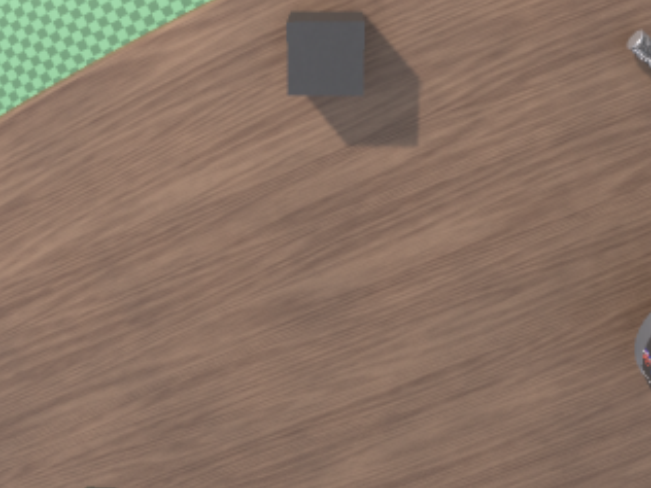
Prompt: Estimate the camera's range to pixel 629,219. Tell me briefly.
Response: Close to 414 mm.

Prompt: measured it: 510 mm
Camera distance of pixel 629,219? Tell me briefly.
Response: According to the information above, 510 mm.

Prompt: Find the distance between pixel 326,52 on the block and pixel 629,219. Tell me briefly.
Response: Straight line: 232 mm.

